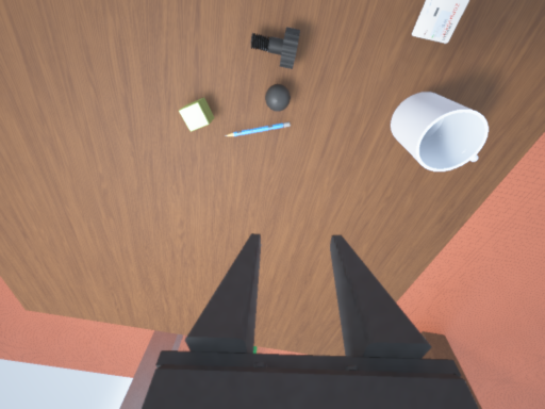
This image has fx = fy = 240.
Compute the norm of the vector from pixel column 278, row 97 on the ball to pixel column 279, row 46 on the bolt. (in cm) ~6.5 centimetres
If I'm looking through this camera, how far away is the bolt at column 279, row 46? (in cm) ~33.5 centimetres
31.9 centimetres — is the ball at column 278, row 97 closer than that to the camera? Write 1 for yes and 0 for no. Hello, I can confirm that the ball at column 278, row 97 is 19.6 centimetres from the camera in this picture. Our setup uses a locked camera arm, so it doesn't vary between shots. 1
